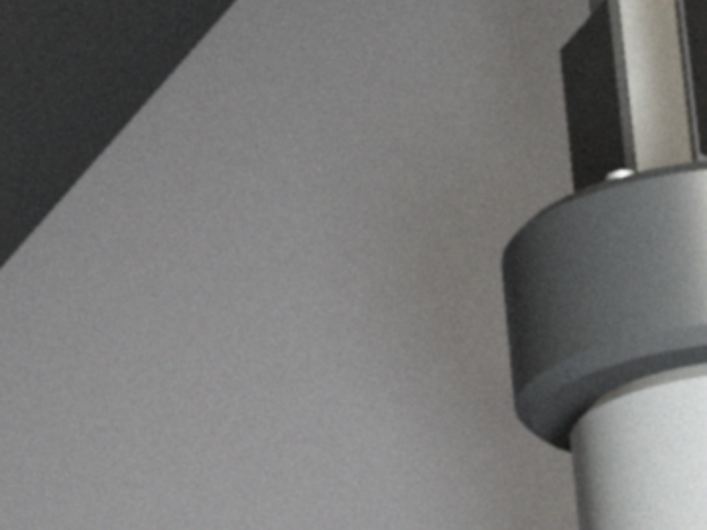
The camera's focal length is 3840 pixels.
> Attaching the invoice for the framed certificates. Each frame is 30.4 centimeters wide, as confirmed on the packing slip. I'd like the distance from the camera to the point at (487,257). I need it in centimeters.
The scene depth at the point at (487,257) is 68.1 centimeters.
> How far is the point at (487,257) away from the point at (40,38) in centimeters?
Between the point at (487,257) and the point at (40,38), the distance is 9.7 centimeters.
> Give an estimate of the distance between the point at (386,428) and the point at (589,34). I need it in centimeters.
Between the point at (386,428) and the point at (589,34), the distance is 7.8 centimeters.
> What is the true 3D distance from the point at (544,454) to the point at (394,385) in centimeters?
Going straight from the point at (544,454) to the point at (394,385) covers 2.9 centimeters.
